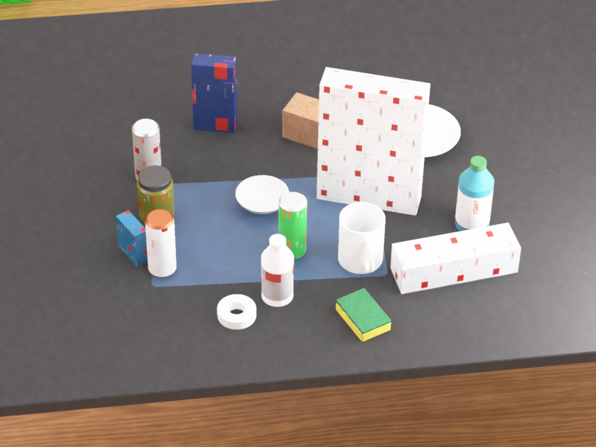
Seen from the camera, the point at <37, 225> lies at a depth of 3.5 m.
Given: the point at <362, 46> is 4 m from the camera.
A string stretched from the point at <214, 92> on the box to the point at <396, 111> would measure 0.5 m.
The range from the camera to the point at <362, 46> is 4 m.
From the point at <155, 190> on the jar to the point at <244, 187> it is 0.2 m.
